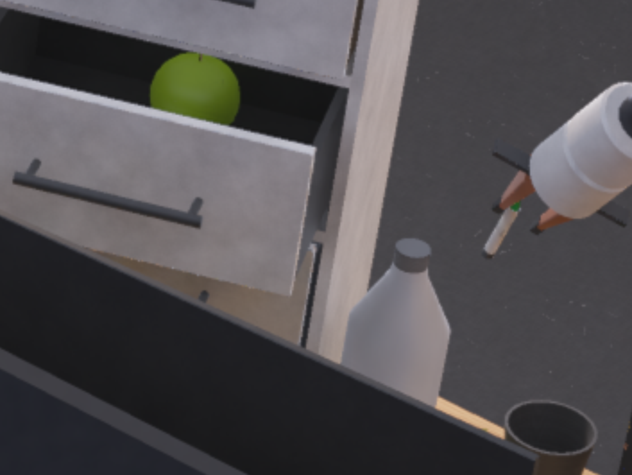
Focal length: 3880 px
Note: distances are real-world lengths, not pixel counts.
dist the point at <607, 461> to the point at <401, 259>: 5ft
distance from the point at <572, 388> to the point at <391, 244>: 1.2ft
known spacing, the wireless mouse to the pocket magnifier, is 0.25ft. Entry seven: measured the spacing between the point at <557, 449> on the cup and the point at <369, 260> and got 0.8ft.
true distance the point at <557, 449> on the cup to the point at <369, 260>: 0.8ft
